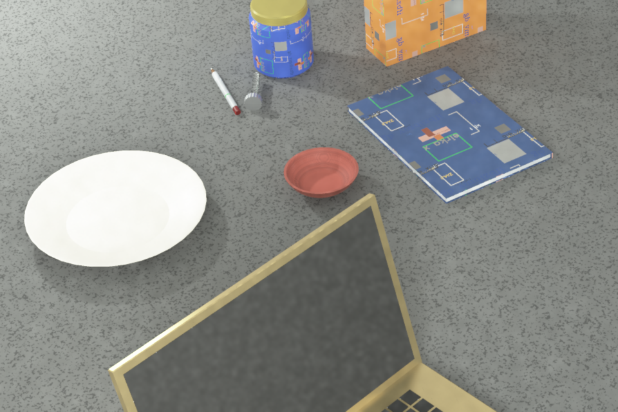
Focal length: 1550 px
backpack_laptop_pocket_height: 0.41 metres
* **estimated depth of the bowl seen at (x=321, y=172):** 1.96 metres
